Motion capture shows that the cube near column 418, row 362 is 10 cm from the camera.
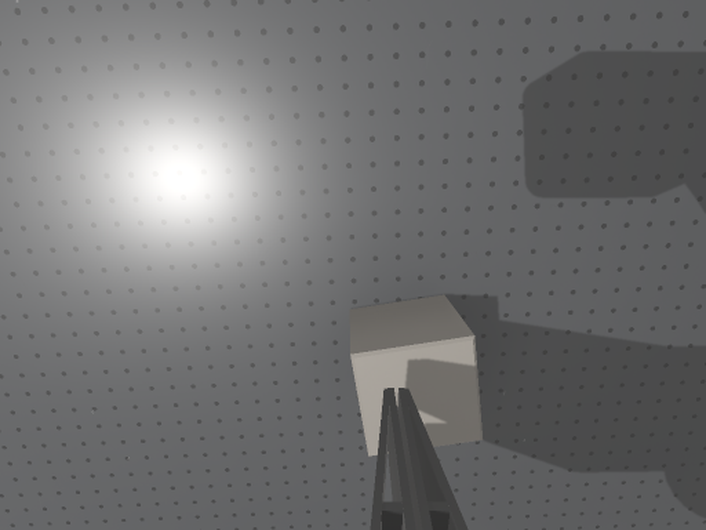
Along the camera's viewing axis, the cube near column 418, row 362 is 10 cm out.
